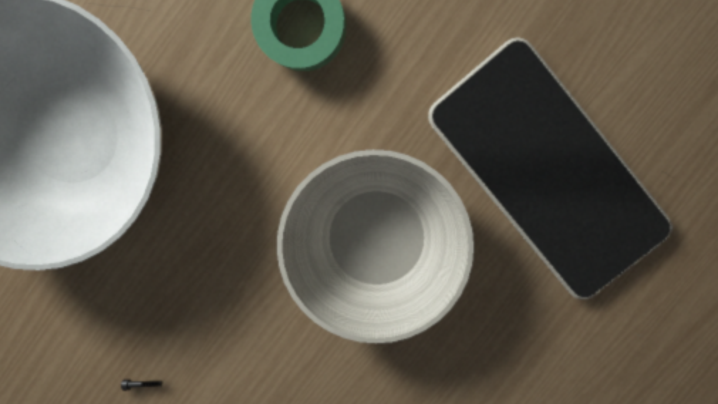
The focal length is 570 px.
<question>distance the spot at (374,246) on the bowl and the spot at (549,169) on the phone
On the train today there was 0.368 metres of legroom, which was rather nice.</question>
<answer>around 0.118 metres</answer>
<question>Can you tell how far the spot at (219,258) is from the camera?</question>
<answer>around 0.371 metres</answer>
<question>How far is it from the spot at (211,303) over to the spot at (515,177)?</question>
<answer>around 0.211 metres</answer>
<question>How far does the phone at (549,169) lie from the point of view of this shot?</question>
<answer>around 0.342 metres</answer>
